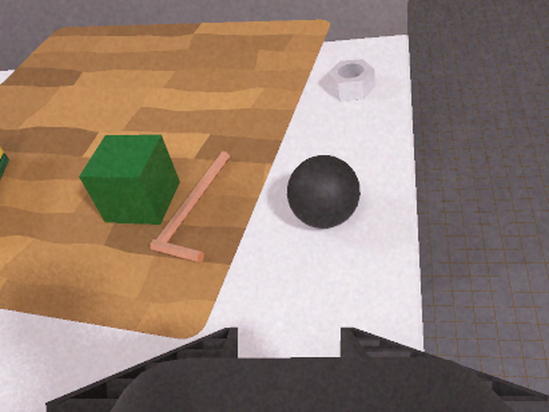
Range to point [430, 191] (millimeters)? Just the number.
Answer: 1399
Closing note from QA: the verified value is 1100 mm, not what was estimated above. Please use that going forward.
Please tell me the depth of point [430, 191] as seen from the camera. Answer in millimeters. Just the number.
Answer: 1100
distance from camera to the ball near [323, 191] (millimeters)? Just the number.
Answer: 198
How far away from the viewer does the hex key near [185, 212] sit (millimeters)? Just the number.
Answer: 233
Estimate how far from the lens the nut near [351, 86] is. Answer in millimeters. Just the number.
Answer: 272
